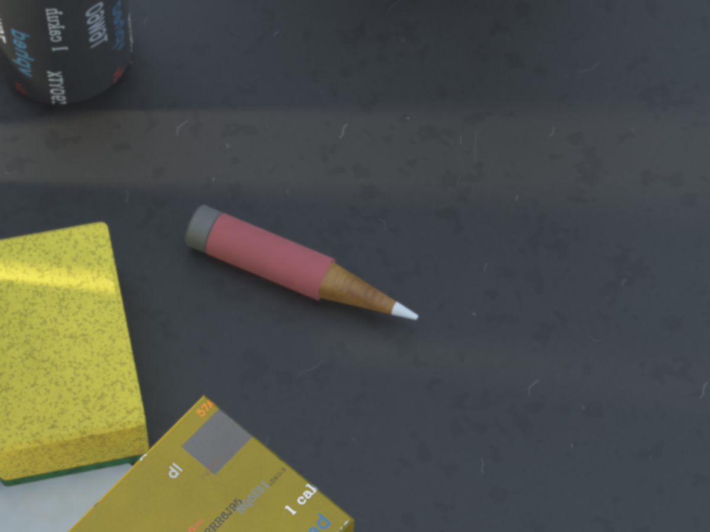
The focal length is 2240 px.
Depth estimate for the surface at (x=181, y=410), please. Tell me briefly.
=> The range from the camera to the surface at (x=181, y=410) is 914 millimetres.
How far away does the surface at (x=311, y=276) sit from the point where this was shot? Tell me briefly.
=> The distance from the camera to the surface at (x=311, y=276) is 925 millimetres.
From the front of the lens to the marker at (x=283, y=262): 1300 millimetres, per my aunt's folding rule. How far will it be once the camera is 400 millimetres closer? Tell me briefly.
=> That would be 900 millimetres.
